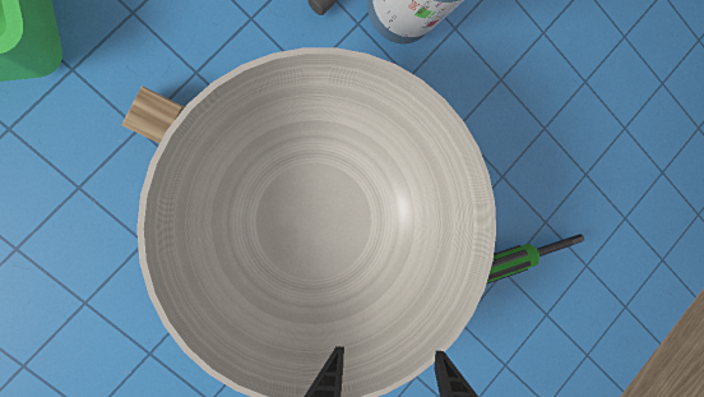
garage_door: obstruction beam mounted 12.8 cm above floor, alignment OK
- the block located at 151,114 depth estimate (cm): 27.1
